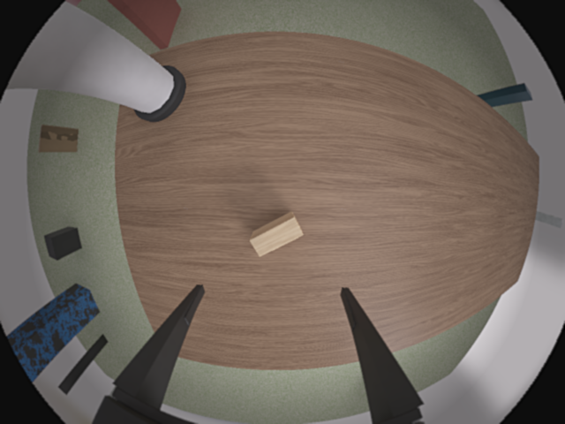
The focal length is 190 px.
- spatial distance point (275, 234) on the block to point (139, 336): 252.1 cm
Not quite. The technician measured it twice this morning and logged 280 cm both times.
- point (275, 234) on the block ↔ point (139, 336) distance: 280 cm
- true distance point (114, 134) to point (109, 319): 244.8 cm
